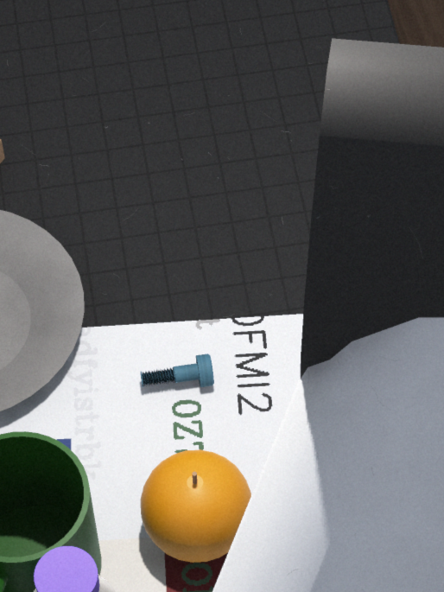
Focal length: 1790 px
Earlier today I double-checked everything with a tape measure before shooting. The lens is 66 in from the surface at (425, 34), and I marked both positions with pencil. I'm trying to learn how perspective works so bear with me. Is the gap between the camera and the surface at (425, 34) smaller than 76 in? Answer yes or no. Yes.
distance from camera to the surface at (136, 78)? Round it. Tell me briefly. The z-distance from the camera to the surface at (136, 78) is 36 in.
